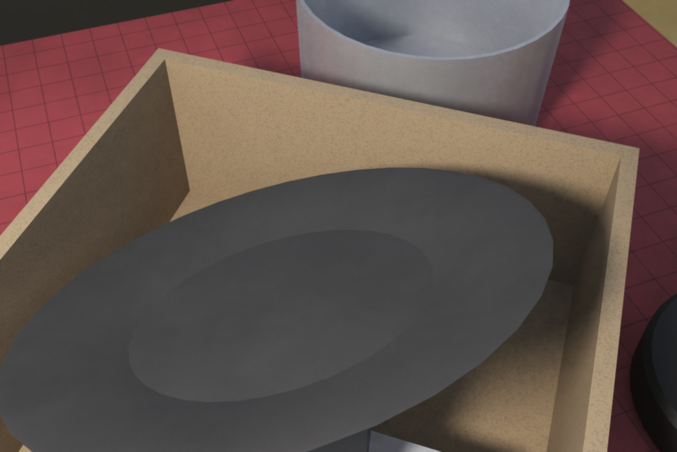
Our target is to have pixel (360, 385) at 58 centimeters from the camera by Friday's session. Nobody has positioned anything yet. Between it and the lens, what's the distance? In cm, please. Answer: Approximately 28 centimeters.
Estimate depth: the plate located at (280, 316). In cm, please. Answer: Approximately 35 centimeters.
